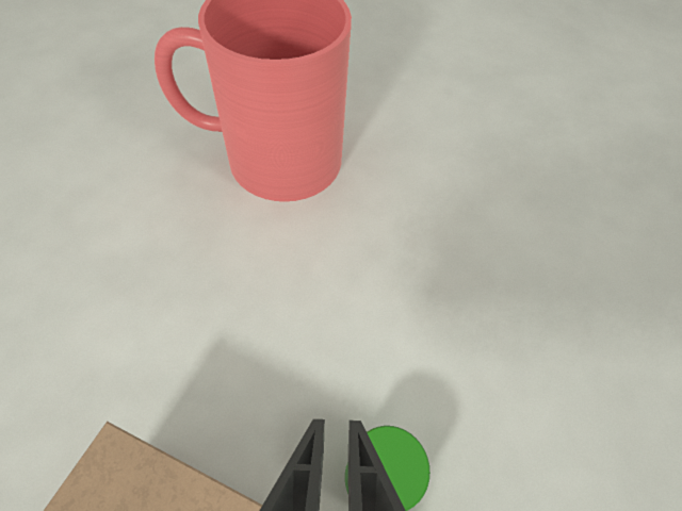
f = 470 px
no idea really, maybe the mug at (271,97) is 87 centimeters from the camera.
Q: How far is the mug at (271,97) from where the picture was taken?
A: 24 centimeters.
